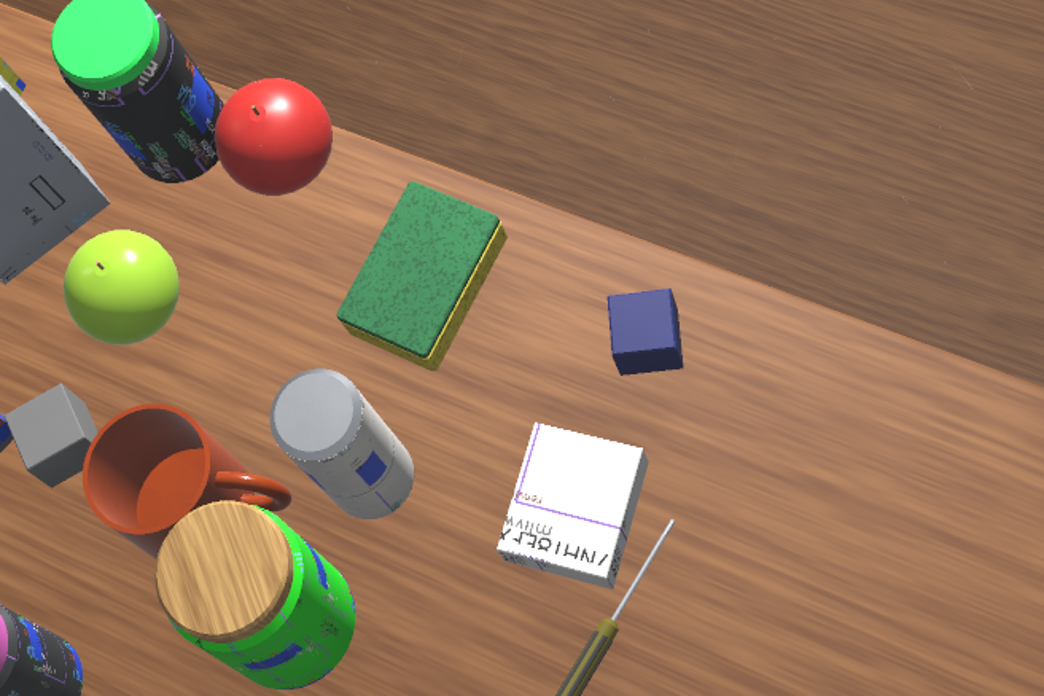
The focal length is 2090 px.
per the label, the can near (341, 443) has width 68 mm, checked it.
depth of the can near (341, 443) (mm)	1521
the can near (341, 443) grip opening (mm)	68
